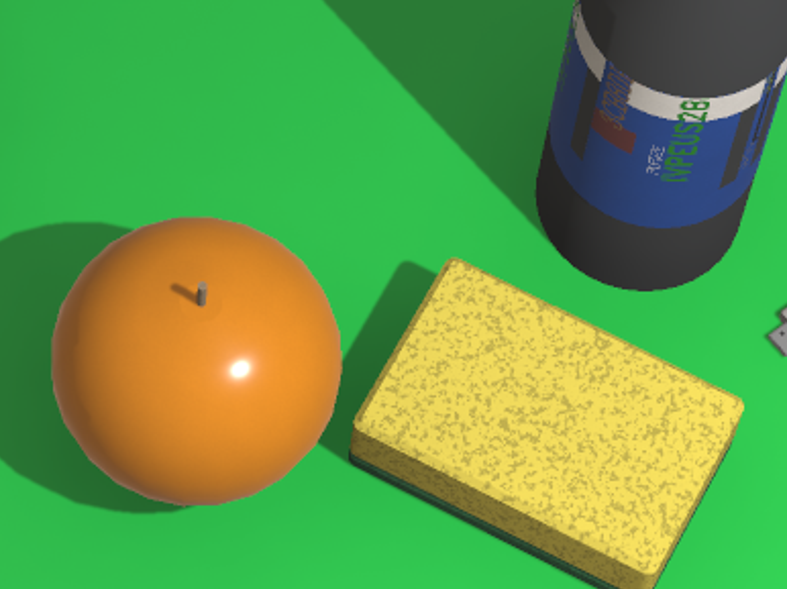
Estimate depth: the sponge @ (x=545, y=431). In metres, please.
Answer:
1.25 meters
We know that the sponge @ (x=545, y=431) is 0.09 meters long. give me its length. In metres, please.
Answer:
0.09 meters
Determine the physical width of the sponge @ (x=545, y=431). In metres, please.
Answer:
0.06 meters
